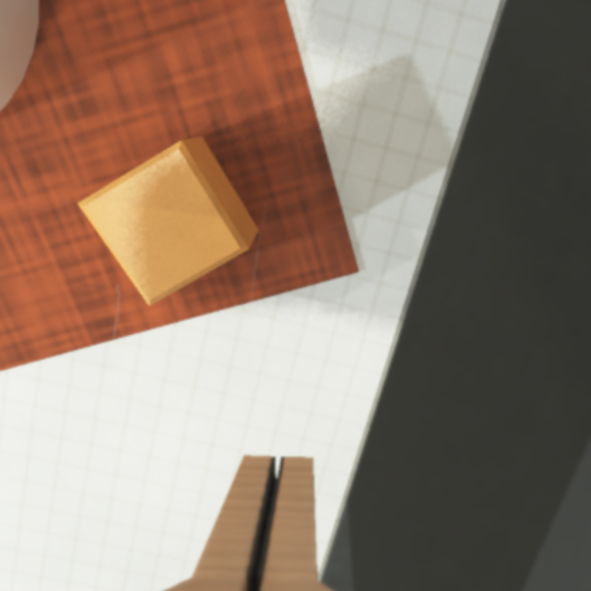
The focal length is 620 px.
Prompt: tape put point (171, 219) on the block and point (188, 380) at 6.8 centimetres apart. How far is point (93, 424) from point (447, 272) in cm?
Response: 48.1 centimetres

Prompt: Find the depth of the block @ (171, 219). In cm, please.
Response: 16.1 centimetres

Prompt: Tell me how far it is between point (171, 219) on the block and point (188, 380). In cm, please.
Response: 6.8 centimetres

